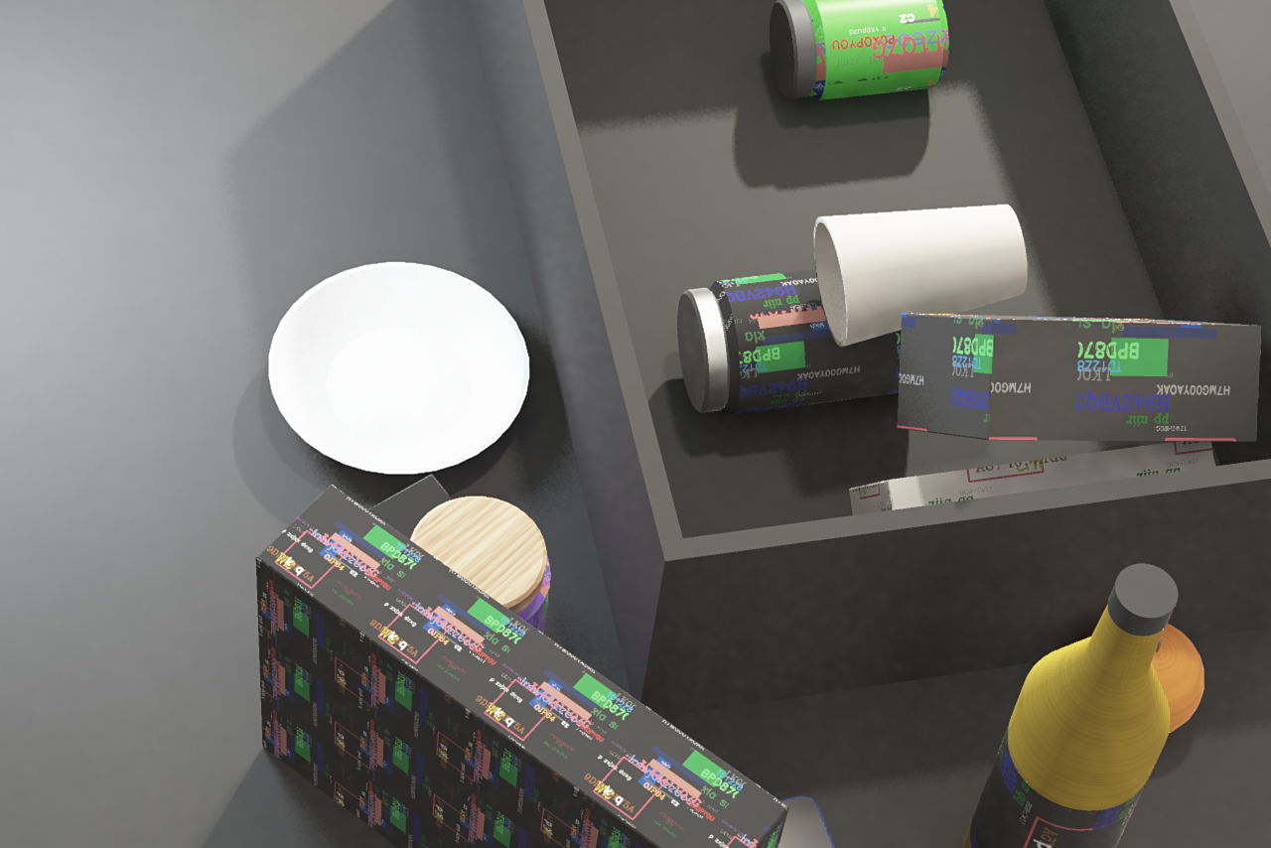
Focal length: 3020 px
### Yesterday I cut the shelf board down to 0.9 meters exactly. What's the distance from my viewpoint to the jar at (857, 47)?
around 1.93 meters

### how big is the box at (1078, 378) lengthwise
around 0.2 meters

